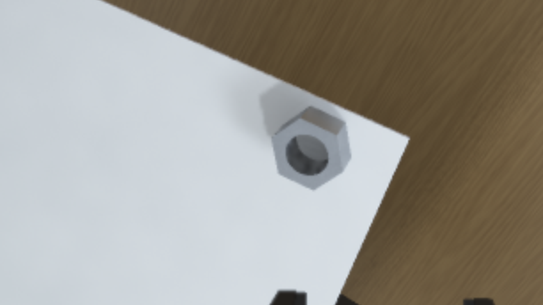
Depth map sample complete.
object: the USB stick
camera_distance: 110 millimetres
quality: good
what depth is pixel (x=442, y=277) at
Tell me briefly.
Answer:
Depth: 1122 millimetres.
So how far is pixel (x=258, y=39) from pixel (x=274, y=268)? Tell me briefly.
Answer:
Looks like 849 millimetres.
